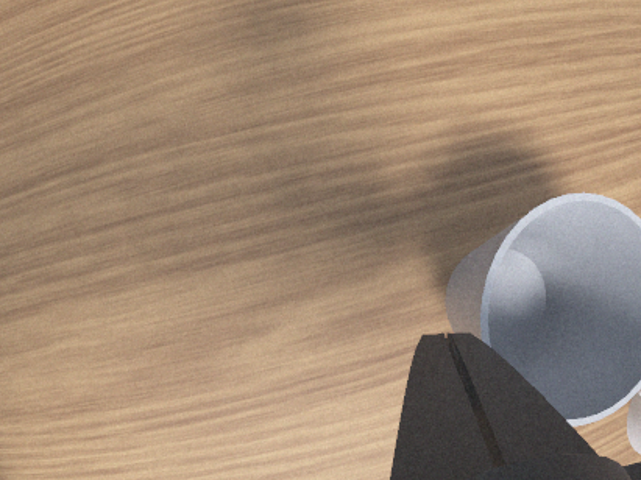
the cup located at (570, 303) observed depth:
22.4 cm
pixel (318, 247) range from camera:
25.1 cm
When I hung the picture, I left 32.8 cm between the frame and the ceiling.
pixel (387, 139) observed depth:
25.6 cm
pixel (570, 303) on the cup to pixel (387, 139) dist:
13.6 cm
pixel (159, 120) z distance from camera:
25.5 cm
